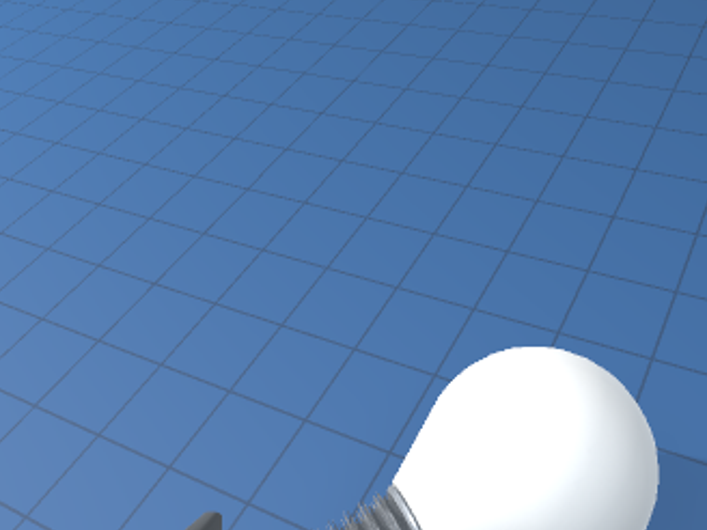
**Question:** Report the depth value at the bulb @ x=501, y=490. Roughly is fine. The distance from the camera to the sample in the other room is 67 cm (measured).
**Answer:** 16 cm

